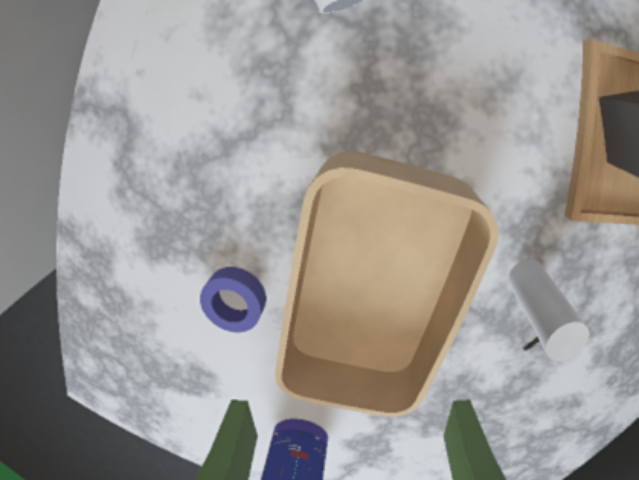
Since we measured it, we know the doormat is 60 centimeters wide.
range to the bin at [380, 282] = 28.3 centimeters
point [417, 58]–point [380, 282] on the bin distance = 16.6 centimeters
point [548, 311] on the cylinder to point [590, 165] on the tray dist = 11.7 centimeters
